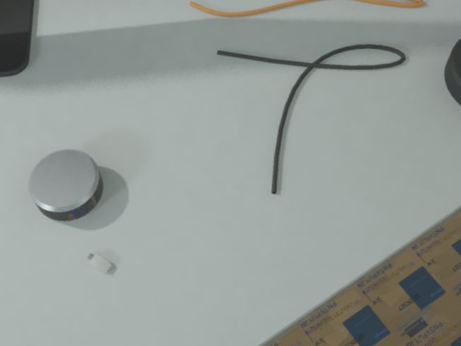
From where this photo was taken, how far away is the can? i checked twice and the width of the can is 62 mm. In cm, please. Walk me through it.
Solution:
Physical size ≈ 6.2 cm, as given
Edge pixels: (32, 199), (99, 171)
Apparent size = √((99 - 32)² + (199 - 171)²) = 73 px
Focal length ≈ 620 px
Depth = focal length × physical size / apparent size = 620 × 6.2 / 73 = 52.7 cm
